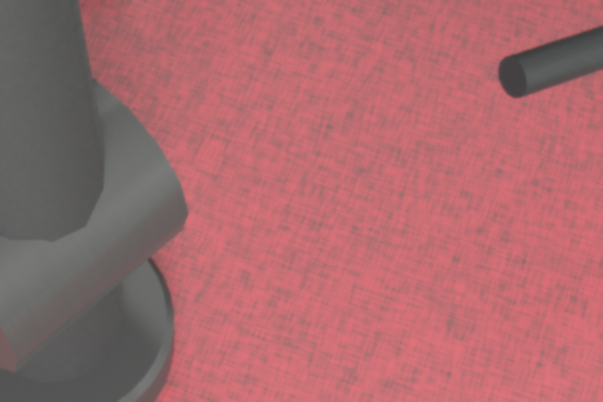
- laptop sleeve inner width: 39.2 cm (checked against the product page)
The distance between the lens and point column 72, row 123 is 53.7 cm.
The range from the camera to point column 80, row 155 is 55.6 cm.
